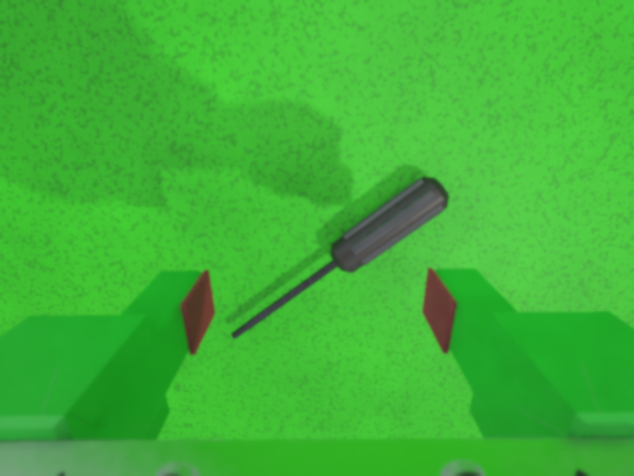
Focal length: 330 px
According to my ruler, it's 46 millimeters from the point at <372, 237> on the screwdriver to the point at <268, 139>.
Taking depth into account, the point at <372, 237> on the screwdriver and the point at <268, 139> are 46 millimeters apart.
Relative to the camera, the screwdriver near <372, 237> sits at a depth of 104 millimeters.
